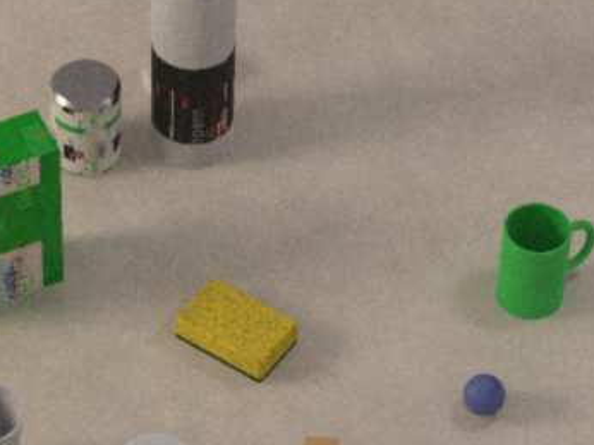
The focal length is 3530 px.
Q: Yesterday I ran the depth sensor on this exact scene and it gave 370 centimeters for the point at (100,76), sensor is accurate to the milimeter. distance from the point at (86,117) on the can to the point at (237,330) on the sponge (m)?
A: 0.29
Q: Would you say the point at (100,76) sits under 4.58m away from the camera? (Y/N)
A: Y.
